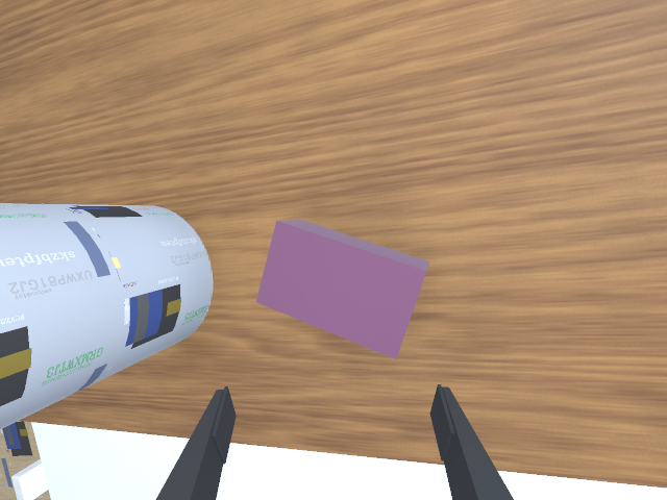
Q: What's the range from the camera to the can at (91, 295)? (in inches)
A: approximately 4.6 inches
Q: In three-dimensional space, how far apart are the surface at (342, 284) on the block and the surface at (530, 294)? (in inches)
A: approximately 2.9 inches
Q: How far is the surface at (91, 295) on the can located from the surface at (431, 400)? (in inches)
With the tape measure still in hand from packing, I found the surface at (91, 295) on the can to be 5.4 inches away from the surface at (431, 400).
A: 5.4 inches
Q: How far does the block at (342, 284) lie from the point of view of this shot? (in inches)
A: approximately 5.4 inches
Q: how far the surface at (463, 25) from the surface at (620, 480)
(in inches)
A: approximately 7.2 inches
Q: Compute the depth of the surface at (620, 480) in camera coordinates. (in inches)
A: approximately 5.4 inches
